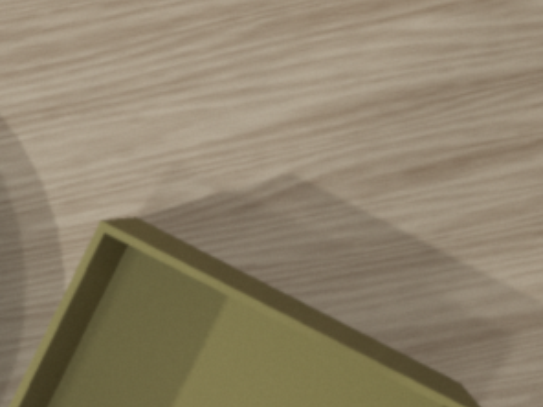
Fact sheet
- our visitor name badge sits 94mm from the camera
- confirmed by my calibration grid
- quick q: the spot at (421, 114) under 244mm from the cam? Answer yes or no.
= No
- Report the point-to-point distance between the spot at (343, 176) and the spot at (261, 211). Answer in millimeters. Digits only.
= 32
